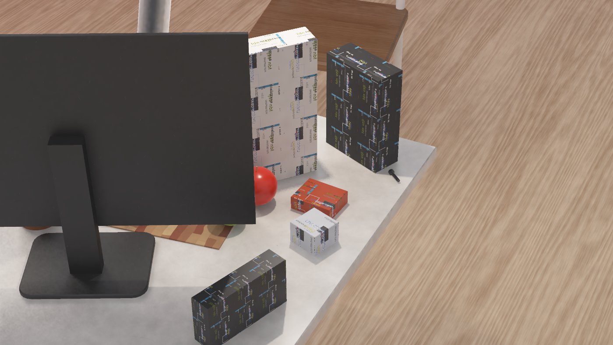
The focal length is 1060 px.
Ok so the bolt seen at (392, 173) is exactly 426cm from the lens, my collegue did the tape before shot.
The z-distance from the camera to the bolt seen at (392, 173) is 426cm.
